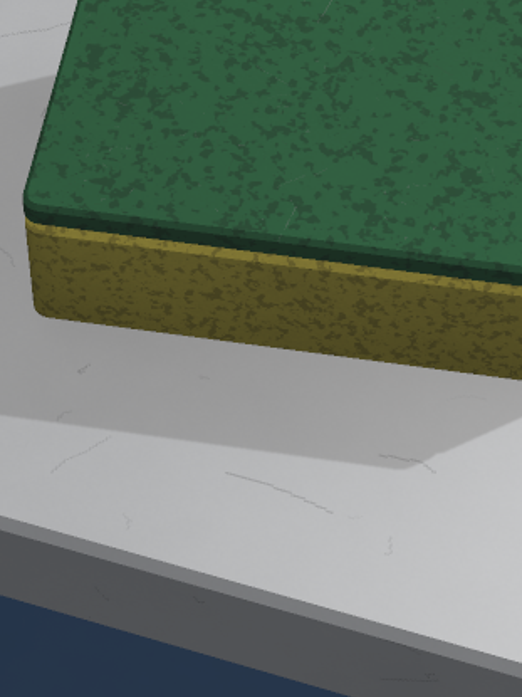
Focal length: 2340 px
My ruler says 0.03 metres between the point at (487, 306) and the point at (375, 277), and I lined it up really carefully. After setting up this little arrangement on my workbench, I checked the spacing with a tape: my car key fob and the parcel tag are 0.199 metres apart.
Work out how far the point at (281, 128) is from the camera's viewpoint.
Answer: 0.615 metres
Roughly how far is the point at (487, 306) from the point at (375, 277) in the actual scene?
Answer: 0.03 metres
